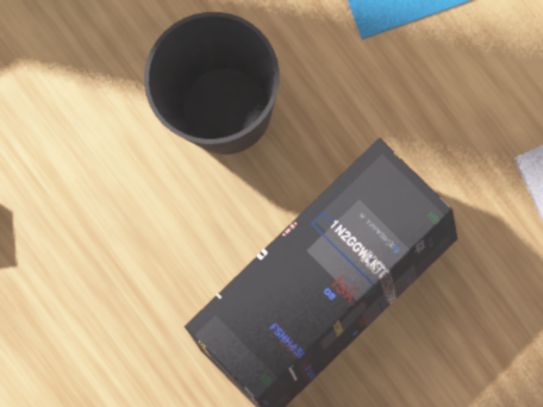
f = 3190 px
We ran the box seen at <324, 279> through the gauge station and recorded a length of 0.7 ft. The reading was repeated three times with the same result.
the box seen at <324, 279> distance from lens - 8 ft
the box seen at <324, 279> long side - 0.7 ft
